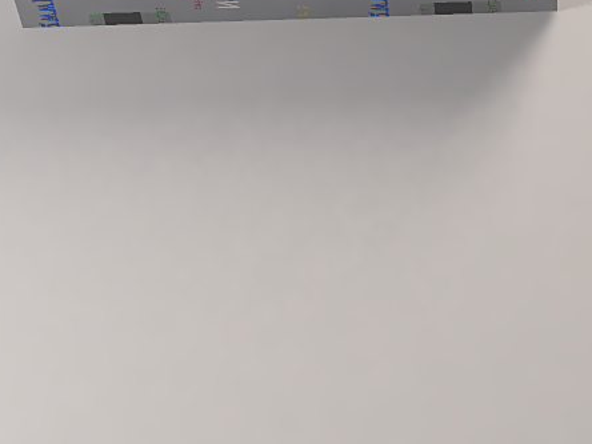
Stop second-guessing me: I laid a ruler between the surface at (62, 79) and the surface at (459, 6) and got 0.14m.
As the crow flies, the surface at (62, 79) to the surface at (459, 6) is 0.14m.
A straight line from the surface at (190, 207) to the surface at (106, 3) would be 0.08m long.
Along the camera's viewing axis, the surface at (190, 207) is 1.58m out.
